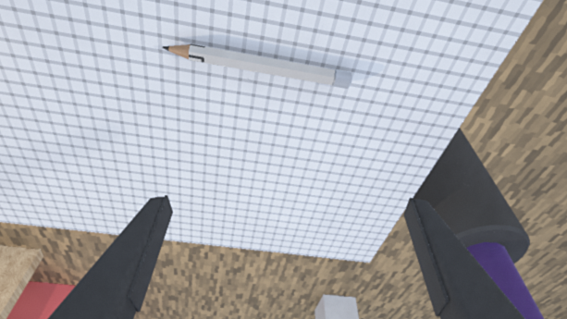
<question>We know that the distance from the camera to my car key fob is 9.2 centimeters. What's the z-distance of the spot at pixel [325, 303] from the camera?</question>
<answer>196.4 centimeters</answer>
